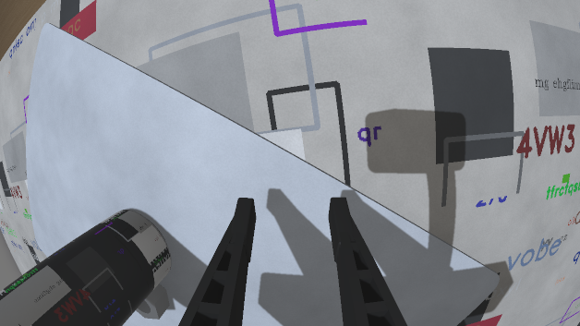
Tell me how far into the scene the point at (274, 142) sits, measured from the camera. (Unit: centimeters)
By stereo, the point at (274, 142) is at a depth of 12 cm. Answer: 12 cm, going by the figure you gave.
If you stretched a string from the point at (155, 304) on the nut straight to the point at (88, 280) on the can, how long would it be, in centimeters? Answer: It comes to 8 cm.
